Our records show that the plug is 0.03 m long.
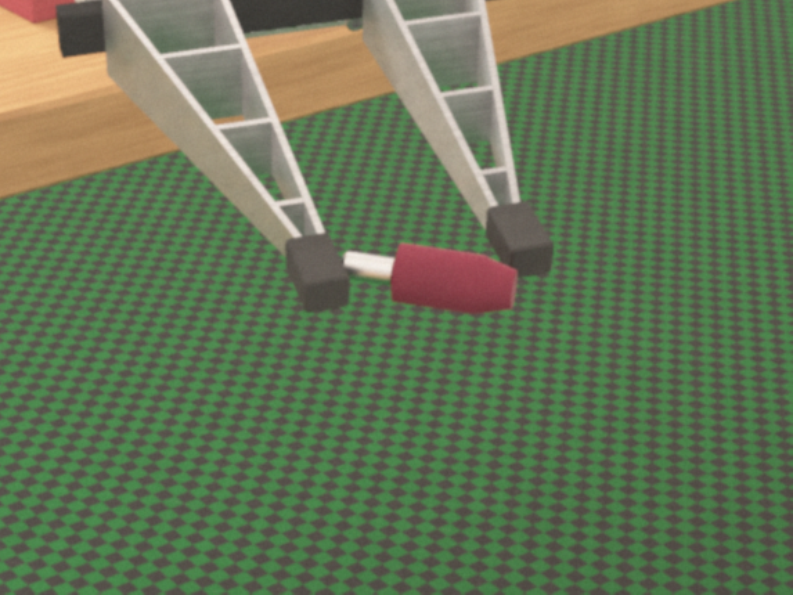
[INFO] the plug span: 0.03 m
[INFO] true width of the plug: 0.01 m
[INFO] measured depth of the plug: 0.371 m
